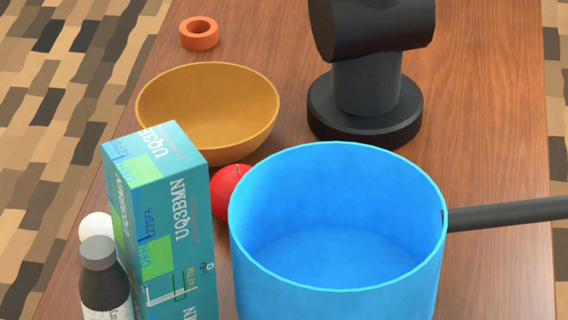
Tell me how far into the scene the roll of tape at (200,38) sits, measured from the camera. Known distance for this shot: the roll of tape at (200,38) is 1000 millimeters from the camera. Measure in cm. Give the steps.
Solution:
Distance = 100.0 cm (your figure)
So the depth is 100.0 cm.
